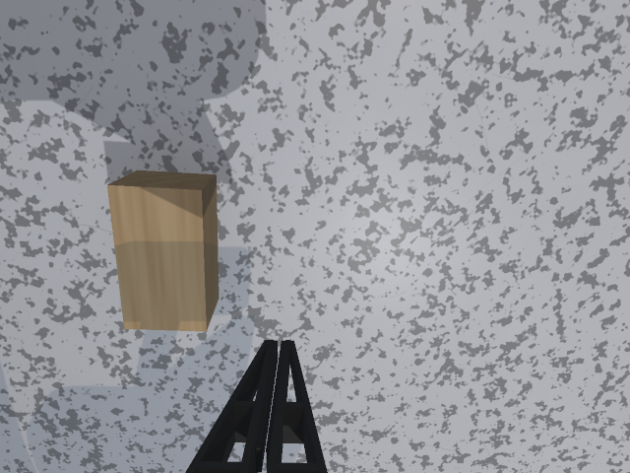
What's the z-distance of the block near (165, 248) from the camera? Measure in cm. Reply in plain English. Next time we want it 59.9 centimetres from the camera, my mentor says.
Measured from the camera, the block near (165, 248) is 17.1 centimetres away.

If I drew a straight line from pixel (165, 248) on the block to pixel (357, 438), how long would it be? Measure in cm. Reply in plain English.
The vector from pixel (165, 248) on the block to pixel (357, 438) has a length of 17.9 centimetres.

